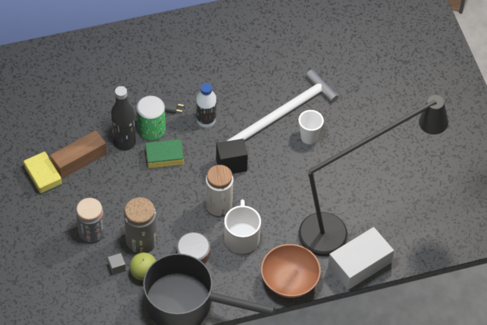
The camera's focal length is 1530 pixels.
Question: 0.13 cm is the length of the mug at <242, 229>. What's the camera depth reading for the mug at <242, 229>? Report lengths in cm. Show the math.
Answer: 0.13 cm can't be right, so I'll go by the picture.
Real span: about 13.4 cm
Endpoints: (240, 253), (244, 201)
Span in pixels = sqrt((244 - 240)^2 + (253 - 201)^2) = 52 px
Depth = focal length * real span / span in pixels = 1530 * 13.4 / 52 = 394.3 cm
